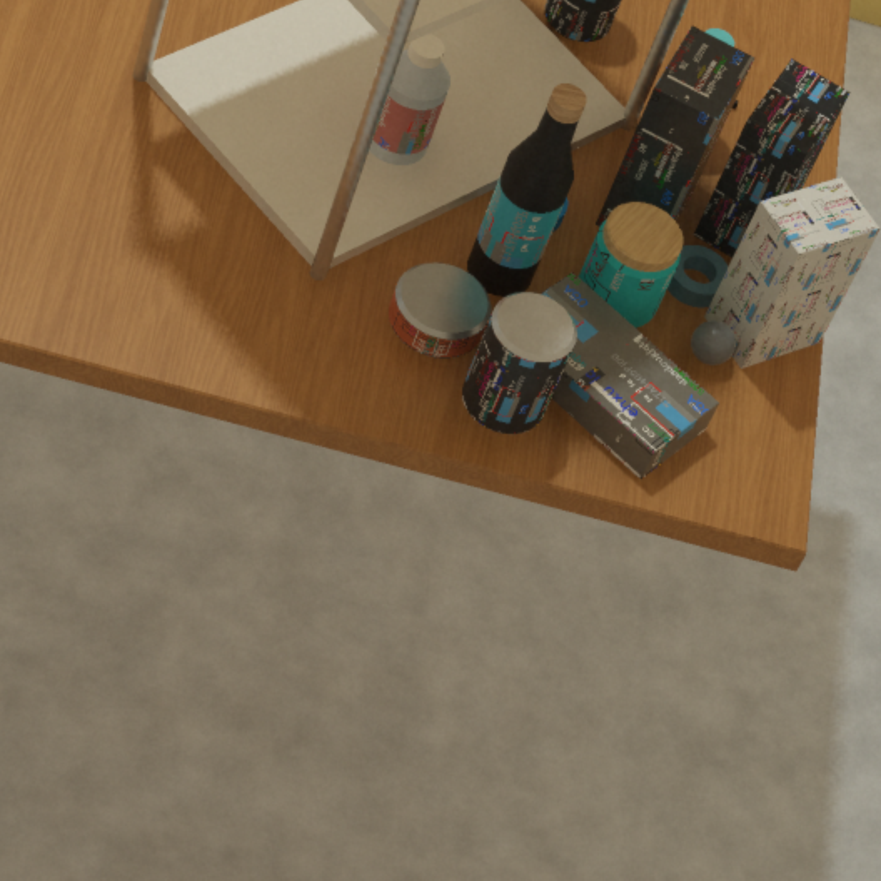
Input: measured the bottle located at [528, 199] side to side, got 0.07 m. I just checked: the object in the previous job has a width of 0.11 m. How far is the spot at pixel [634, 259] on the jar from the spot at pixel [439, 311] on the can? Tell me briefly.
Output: 0.22 m
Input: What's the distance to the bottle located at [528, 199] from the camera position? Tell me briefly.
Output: 3.33 m from the camera.
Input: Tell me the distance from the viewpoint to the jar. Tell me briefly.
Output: Depth: 3.38 m.
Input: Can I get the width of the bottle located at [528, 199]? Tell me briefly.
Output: 0.07 m
